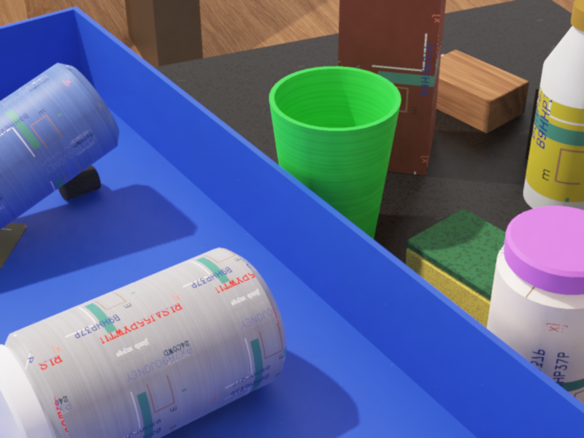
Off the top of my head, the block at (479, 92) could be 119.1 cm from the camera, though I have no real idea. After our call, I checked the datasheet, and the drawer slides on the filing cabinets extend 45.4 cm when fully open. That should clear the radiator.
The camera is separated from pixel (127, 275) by 66 cm.
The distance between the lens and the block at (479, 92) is 80.4 cm.
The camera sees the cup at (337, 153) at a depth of 61.1 cm.
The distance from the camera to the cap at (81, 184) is 72.4 cm.
